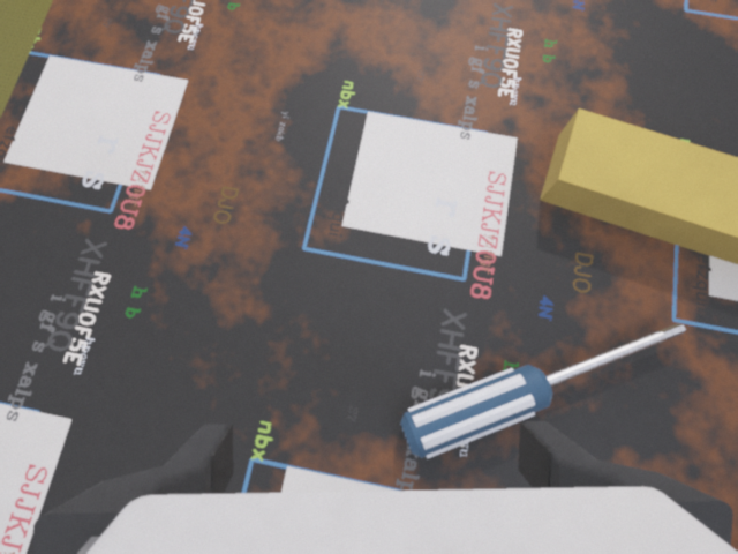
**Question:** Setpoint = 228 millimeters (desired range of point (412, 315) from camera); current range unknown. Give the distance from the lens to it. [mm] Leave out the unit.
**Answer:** 204

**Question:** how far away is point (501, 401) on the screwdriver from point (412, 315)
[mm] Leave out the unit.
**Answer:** 53

